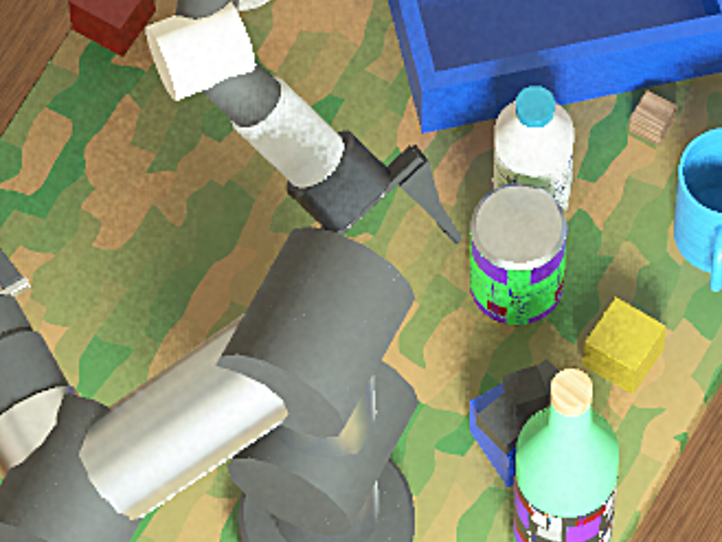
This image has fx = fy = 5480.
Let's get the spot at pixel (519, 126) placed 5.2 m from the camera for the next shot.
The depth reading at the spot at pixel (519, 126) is 4.2 m.
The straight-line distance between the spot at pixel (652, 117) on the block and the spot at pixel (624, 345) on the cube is 0.2 m.
